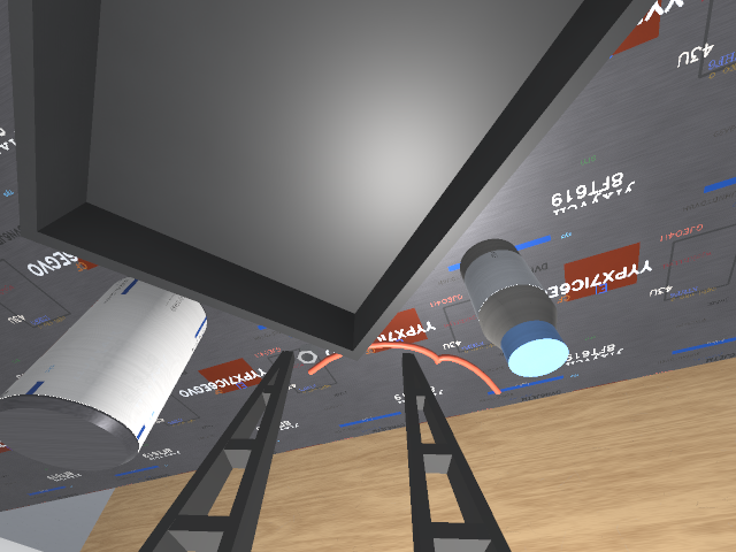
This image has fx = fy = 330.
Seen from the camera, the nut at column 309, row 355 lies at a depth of 30 cm.
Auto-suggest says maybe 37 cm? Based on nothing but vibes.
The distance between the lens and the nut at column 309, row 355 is 30 cm.
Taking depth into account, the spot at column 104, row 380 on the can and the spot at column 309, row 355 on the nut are 15 cm apart.
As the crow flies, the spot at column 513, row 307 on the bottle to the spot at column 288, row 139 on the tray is 16 cm.
